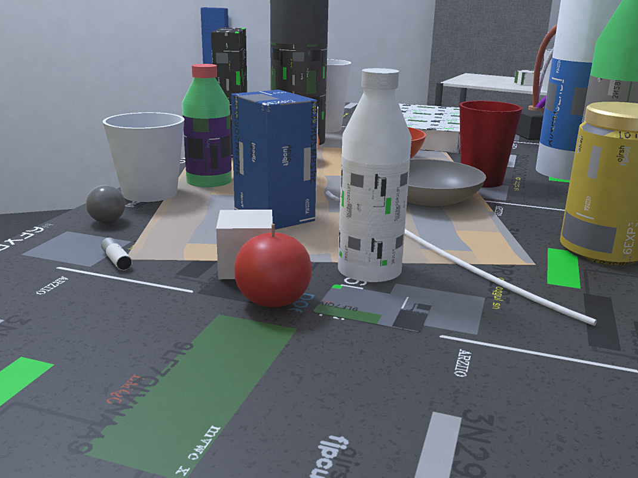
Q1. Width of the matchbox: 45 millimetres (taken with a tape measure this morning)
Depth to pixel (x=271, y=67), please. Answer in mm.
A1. 999 millimetres

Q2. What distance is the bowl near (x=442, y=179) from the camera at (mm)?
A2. 822 millimetres

